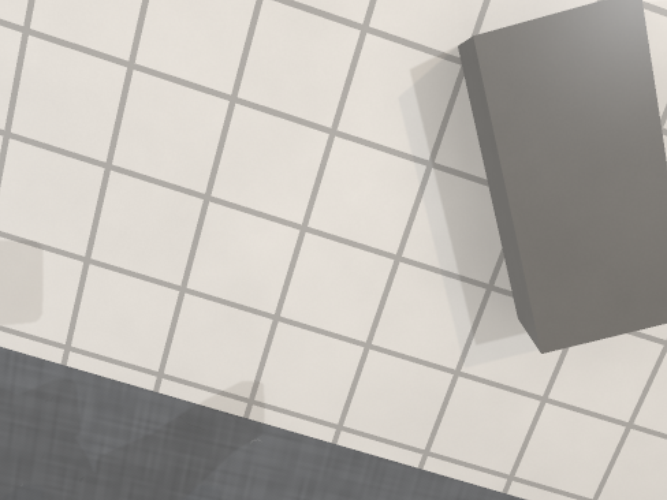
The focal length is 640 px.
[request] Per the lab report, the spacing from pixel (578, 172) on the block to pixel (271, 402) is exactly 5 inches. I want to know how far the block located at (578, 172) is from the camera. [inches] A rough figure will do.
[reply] approximately 7 inches
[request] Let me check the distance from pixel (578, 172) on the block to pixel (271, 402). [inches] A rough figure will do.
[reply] 5 inches
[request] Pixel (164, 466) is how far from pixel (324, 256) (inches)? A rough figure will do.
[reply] approximately 4 inches
